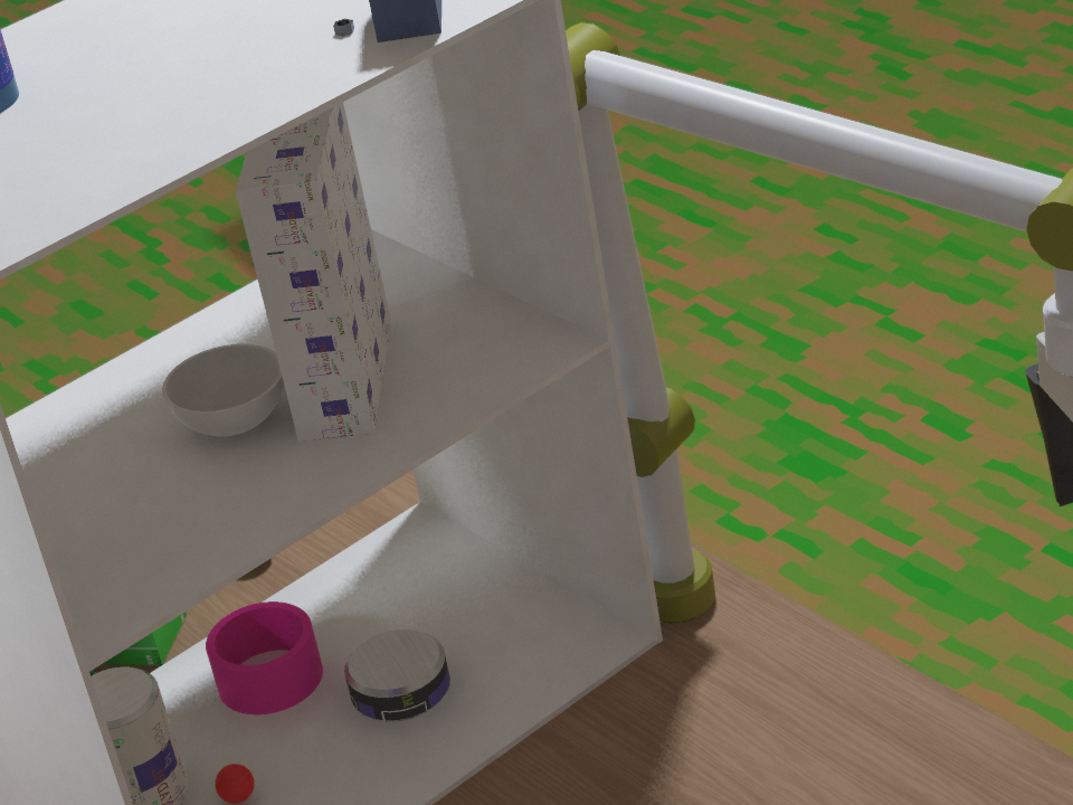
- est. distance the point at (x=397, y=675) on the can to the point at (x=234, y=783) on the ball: 0.16 metres
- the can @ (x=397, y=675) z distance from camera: 2.02 metres
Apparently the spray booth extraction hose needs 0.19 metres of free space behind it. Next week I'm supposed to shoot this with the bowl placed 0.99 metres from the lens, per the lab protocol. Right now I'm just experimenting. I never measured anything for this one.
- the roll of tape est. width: 0.09 metres
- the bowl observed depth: 1.91 metres
